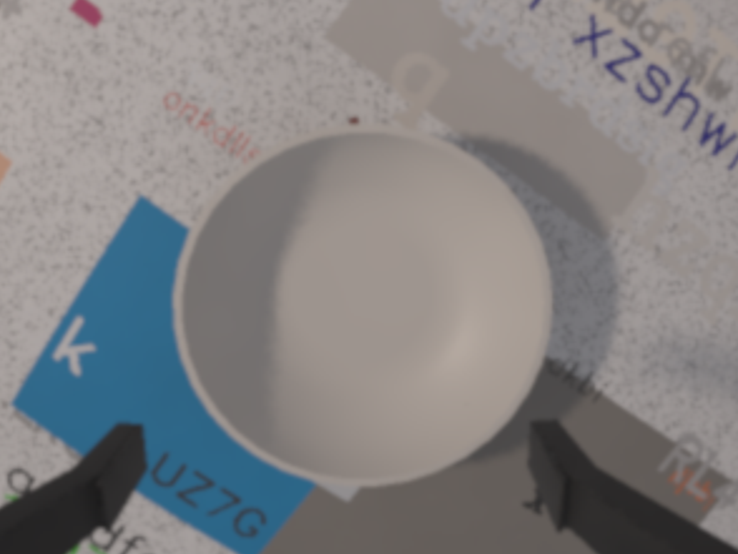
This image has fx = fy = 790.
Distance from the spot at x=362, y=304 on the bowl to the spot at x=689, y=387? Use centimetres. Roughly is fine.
My estimate is 15 cm.
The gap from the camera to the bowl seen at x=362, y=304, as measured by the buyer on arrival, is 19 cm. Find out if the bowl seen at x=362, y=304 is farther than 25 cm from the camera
No
